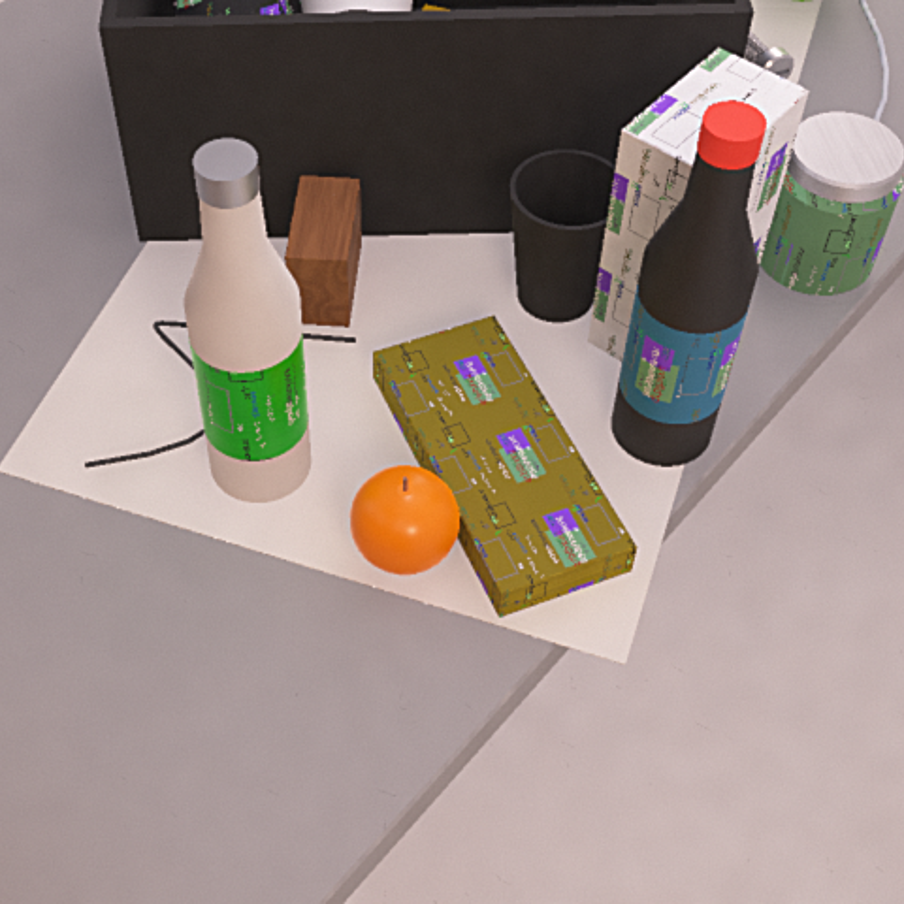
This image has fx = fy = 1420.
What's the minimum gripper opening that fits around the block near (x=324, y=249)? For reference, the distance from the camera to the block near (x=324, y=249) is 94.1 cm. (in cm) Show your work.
Depth: about 94.1 cm (given)
Endpoints: (288, 247), (359, 255)
Size in pixels = sqrt((359 - 288)^2 + (255 - 247)^2) = 71 px
Actual size = depth * size in pixels / focal length = 94.1 * 71 / 1420 = 4.7 cm
